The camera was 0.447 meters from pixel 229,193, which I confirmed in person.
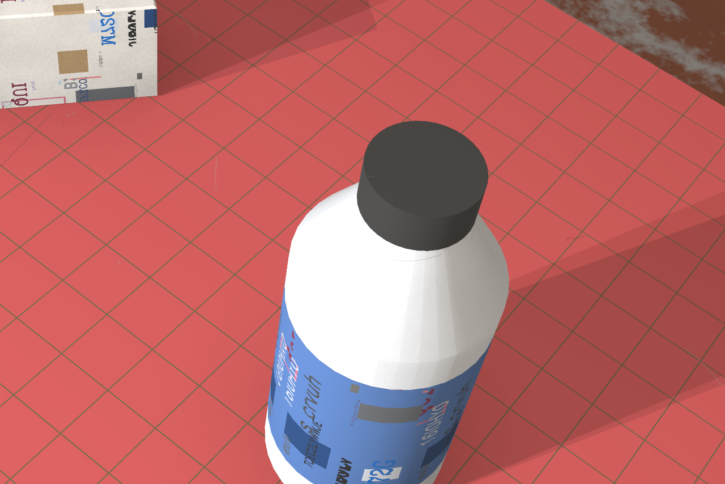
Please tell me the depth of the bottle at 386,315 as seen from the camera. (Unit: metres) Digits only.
0.299
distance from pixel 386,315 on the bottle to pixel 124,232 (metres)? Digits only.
0.161
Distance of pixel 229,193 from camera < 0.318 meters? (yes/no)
No.
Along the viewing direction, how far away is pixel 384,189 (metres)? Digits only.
0.283
